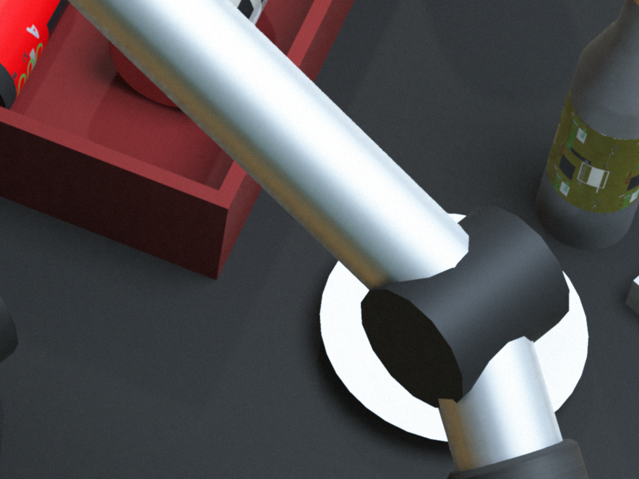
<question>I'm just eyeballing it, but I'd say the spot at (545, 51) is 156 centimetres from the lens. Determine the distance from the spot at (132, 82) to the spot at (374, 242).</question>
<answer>55 centimetres</answer>
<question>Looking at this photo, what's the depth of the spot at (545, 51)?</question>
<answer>196 centimetres</answer>
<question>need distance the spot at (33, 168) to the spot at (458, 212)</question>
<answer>26 centimetres</answer>
